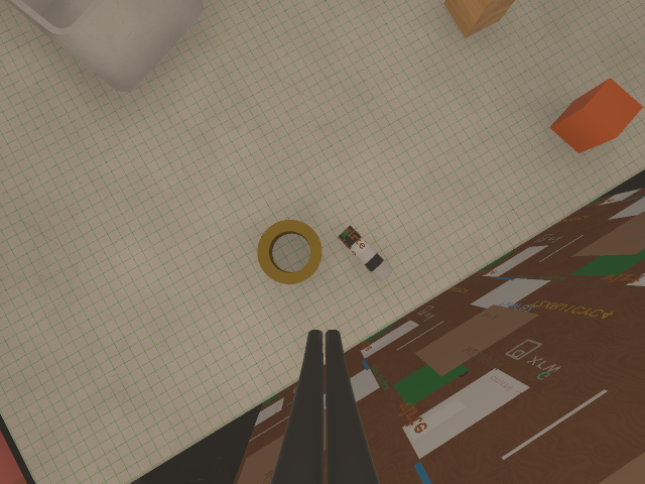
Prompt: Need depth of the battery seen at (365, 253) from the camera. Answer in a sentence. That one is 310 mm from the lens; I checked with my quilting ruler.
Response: The depth at the battery seen at (365, 253) is 310 mm.

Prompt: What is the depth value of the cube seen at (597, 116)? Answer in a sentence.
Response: The z-distance from the camera to the cube seen at (597, 116) is 301 mm.

